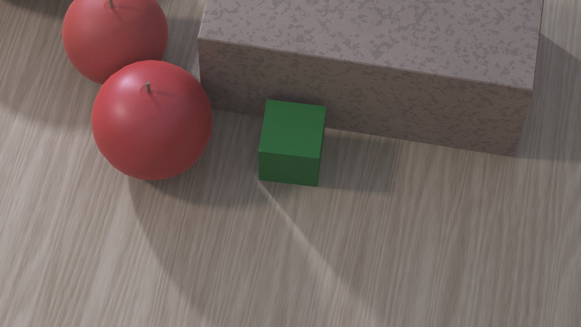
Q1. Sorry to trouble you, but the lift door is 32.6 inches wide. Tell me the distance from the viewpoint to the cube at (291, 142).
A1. 38.3 inches.

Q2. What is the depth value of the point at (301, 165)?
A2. 38.5 inches.

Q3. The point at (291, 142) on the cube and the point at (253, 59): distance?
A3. 2.2 inches.

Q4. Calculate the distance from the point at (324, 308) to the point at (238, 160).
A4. 4.6 inches.

